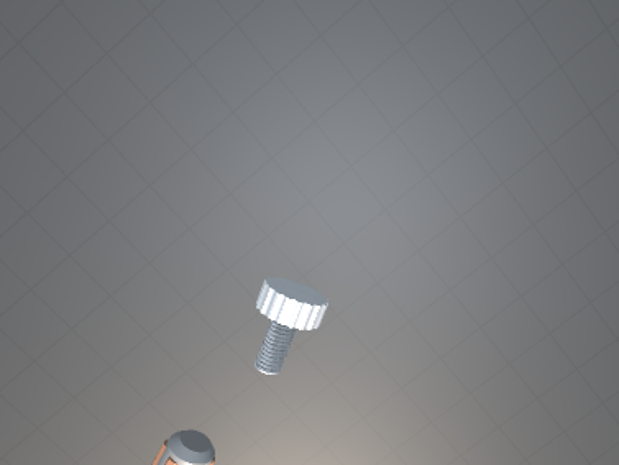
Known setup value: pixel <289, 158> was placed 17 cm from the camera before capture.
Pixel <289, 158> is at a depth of 17 cm.
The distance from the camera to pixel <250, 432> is 19 cm.
